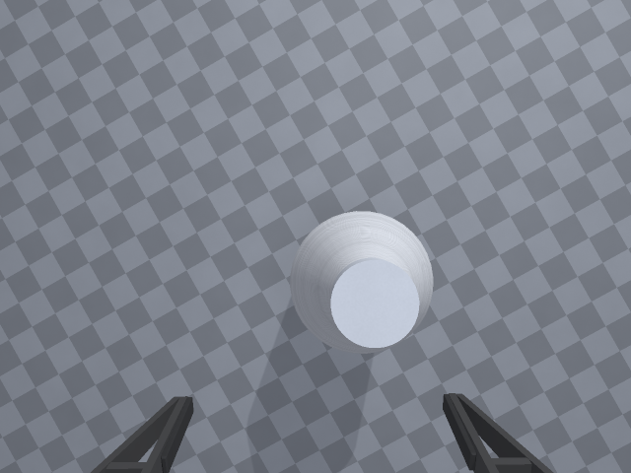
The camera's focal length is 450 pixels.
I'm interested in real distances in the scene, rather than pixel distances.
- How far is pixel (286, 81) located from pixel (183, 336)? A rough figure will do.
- Measured point to point, pixel (286, 81) and pixel (183, 336) are 23 cm apart.
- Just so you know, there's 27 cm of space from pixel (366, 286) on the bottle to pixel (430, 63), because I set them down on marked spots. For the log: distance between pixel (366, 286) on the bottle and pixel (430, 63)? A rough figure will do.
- A string stretched from pixel (366, 286) on the bottle to pixel (430, 63) would measure 27 cm.
